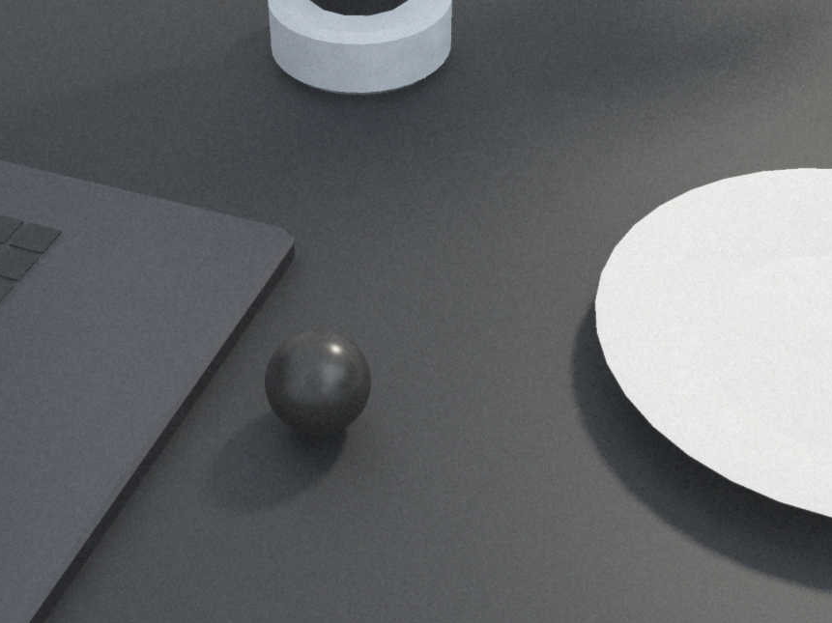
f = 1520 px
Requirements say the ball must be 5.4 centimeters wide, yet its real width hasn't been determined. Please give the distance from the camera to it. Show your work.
True size ≈ 3.9 cm
Endpoints: (265, 382), (370, 382)
Size in pixels = 370 - 265 = 105 px
Depth = focal length × true size / size in pixels = 1520 × 3.9 / 105 = 56.5 cm
